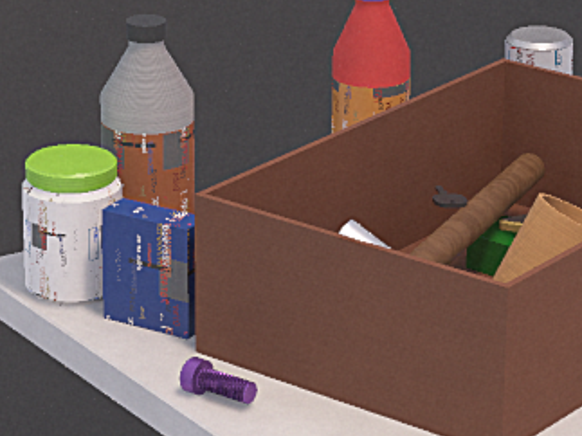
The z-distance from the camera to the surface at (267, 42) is 260 centimeters.
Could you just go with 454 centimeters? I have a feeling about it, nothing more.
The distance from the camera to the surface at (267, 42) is 260 centimeters.
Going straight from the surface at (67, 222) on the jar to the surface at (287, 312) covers 20 centimeters.
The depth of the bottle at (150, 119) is 204 centimeters.
